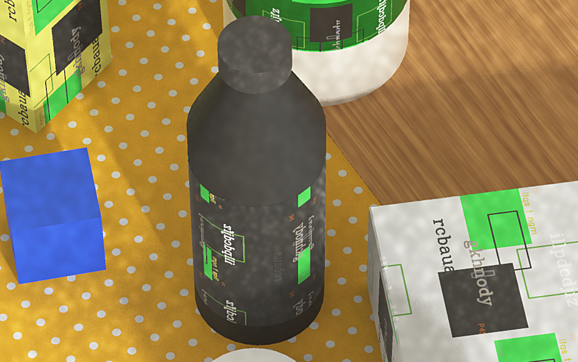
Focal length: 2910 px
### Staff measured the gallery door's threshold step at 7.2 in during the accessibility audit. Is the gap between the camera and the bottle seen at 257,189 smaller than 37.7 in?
No

